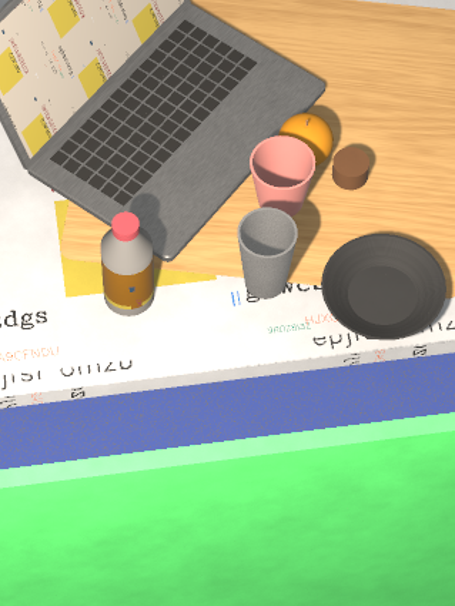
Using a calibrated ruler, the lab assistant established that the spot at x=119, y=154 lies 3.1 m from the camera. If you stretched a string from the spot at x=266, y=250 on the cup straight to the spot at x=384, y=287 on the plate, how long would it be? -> 0.17 m
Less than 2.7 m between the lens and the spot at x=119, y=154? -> no
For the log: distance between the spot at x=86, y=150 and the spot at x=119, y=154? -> 0.05 m
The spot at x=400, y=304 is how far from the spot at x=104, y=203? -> 0.43 m
